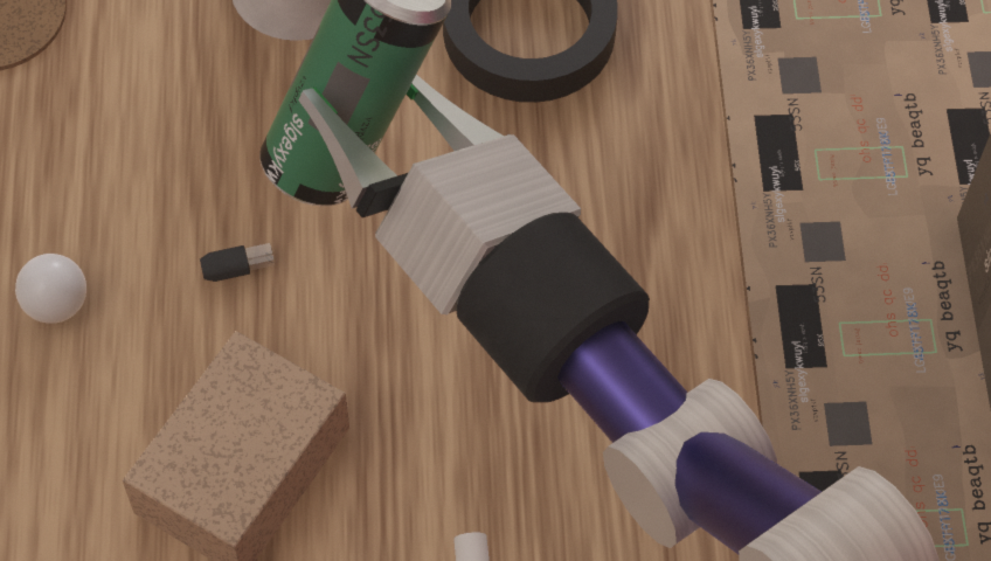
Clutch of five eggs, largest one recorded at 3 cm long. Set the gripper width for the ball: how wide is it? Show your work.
Distance ≈ 120.7 cm
Edge pixels: (26, 313), (75, 264)
Size in pixels = √((75 - 26)² + (313 - 264)²) = 69 px
Focal length ≈ 2130 px
True size = distance · size in pixels / focal length = 120.7 · 69 / 2130 = 3.9 cm
